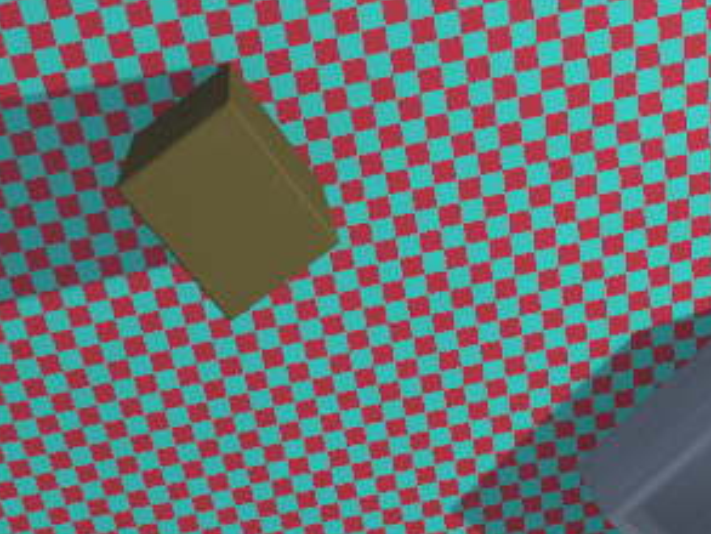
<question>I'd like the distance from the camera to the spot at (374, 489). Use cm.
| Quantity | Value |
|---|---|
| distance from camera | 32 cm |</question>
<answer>The stated value is 32 cm.</answer>
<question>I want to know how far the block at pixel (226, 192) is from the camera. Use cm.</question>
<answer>22.8 cm.</answer>
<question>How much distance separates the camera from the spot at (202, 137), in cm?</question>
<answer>22.3 cm.</answer>
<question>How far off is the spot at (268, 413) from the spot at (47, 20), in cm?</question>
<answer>I get 13 cm.</answer>
